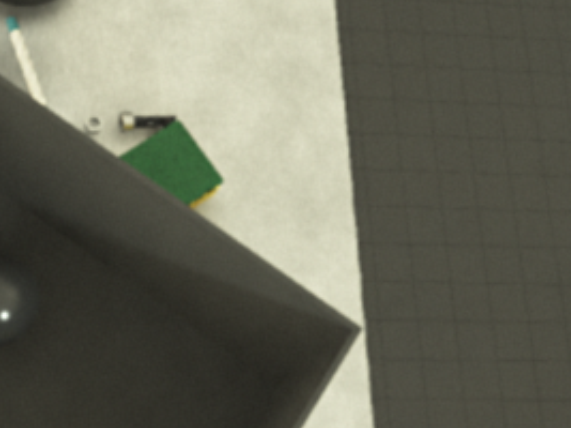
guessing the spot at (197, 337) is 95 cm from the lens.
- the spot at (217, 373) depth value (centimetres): 105.5
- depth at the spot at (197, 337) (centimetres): 105.9
